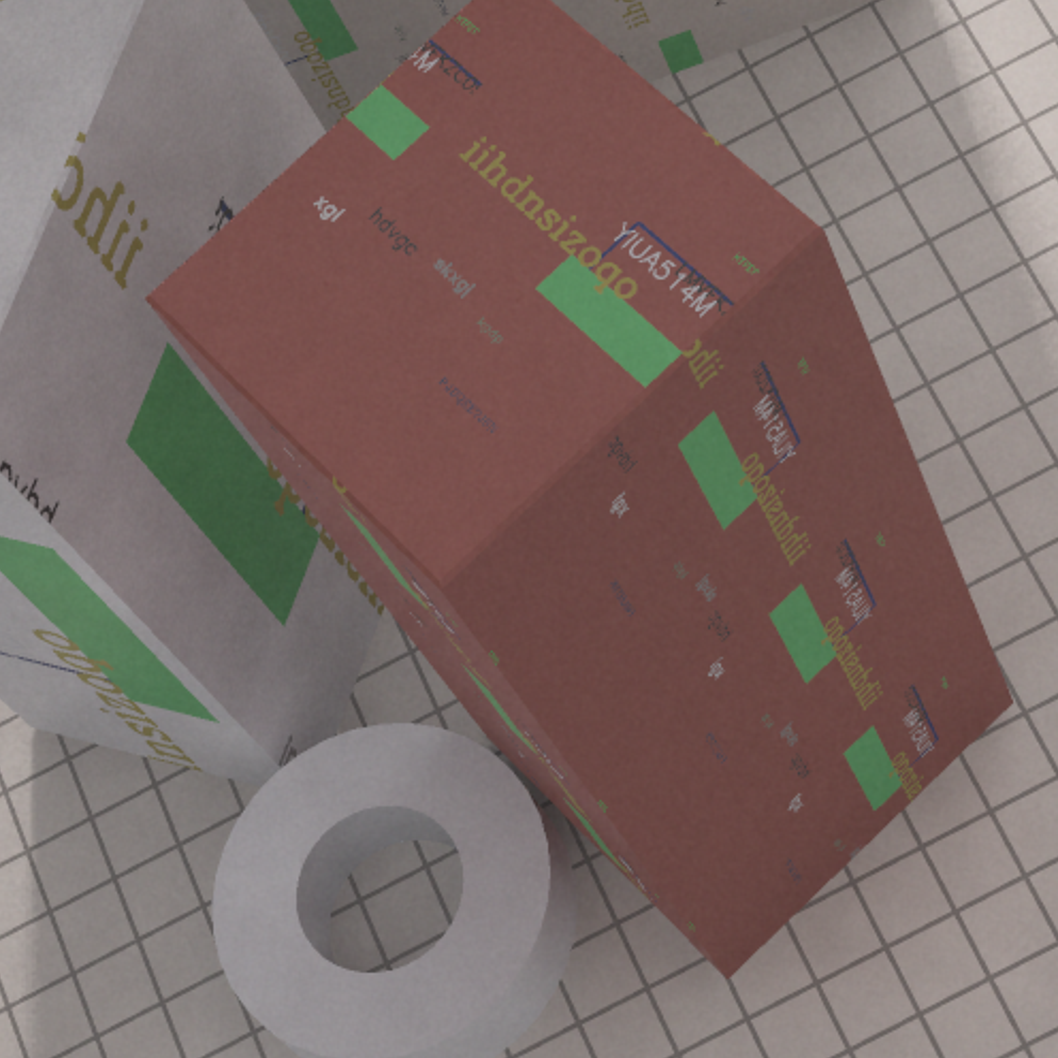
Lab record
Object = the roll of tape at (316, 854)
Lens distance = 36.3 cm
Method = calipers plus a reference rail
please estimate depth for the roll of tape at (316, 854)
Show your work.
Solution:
Depth = 36.3 cm, as given
Answer: 36.3 cm
